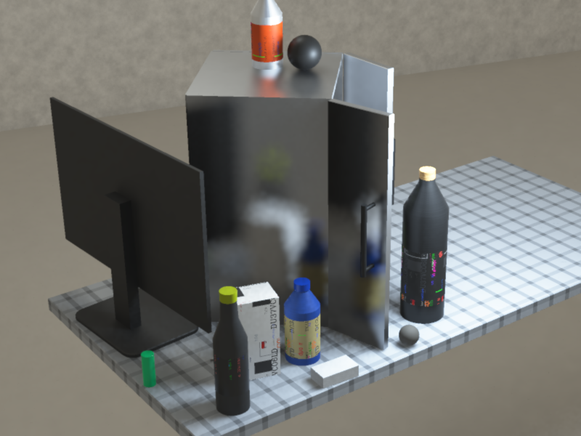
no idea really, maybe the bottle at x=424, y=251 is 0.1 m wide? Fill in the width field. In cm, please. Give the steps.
Distance ≈ 217.4 cm
Edges: (401, 244), (446, 245)
Apparent size = sqrt((446 - 401)^2 + (245 - 244)^2) = 45 px
Focal length ≈ 1130 px
True size = distance * apparent size / focal length = 217.4 * 45 / 1130 = 8.7 cm
